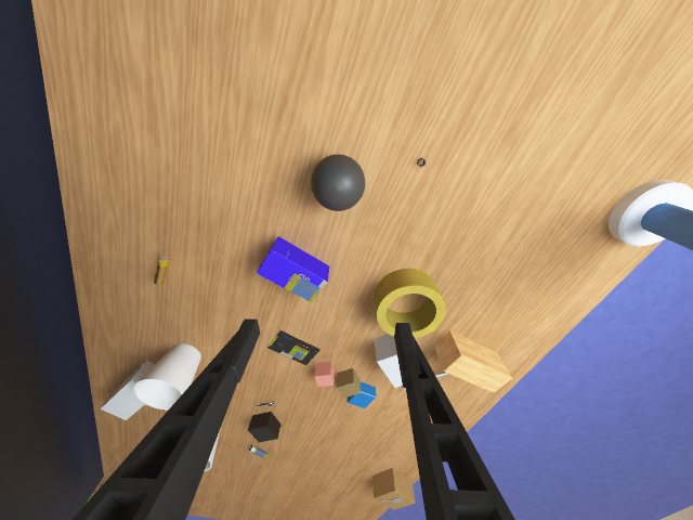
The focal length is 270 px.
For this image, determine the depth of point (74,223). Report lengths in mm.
398 millimeters.
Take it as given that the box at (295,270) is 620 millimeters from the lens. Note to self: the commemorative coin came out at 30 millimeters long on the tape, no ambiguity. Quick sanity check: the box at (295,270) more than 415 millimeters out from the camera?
Yes.
